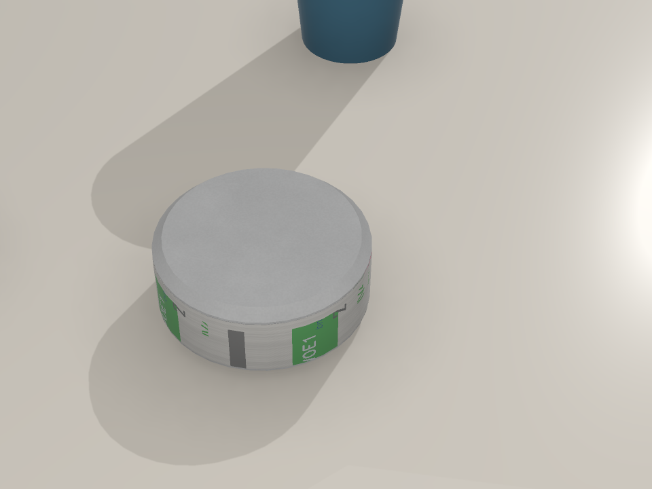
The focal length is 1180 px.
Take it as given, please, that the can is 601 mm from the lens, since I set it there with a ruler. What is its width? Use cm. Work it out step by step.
Distance from the camera = 60.1 cm (from the question)
Edges: (153, 269), (370, 269)
Apparent span = 370 − 153 = 217 px
Real span = distance from the camera × apparent span / focal length = 60.1 × 217 / 1180 = 11.1 cm
